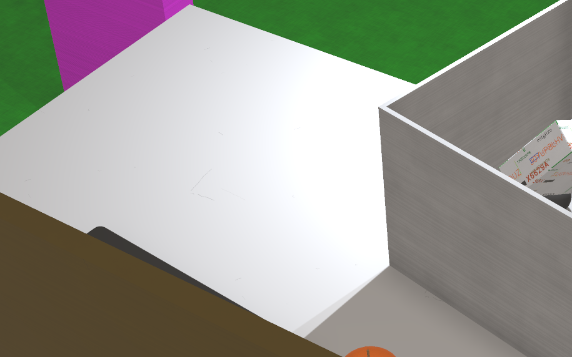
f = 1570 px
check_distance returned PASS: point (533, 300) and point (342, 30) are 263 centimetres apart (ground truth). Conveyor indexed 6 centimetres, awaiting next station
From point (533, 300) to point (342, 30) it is 263 centimetres.
